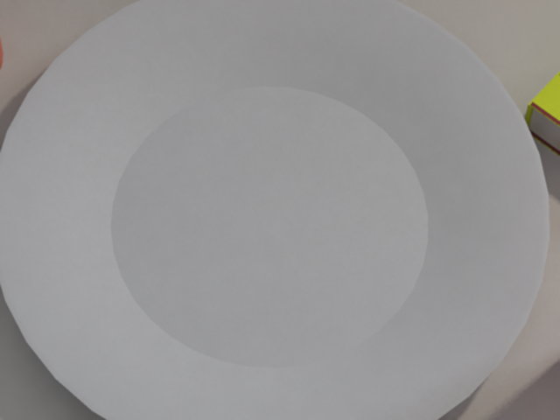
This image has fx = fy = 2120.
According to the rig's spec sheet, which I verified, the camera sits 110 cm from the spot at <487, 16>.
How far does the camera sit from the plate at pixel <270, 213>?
It's 103.8 cm away.
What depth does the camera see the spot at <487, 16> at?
110 cm, going by the figure you gave.
